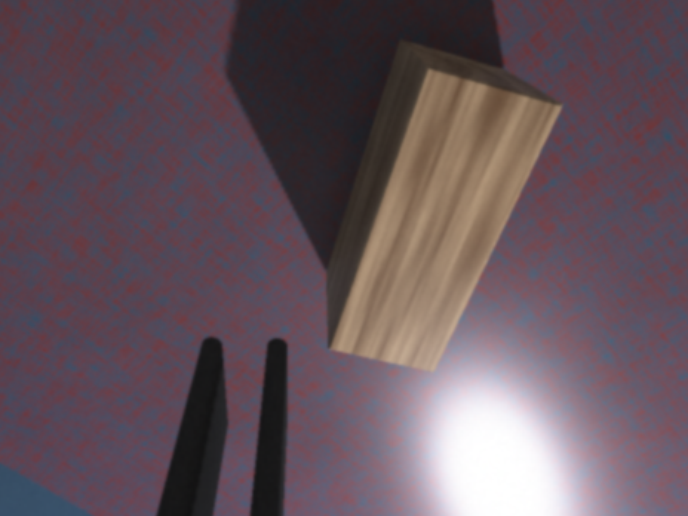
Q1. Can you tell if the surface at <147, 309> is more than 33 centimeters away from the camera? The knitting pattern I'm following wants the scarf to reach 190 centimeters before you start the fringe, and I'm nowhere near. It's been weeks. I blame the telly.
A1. No.

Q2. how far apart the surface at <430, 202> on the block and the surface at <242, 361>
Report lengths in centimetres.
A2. 15 centimeters

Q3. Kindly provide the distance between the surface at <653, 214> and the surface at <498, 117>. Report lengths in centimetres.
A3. Looks like 12 centimeters.

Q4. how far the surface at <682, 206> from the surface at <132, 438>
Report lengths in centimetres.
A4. Straight line: 30 centimeters.

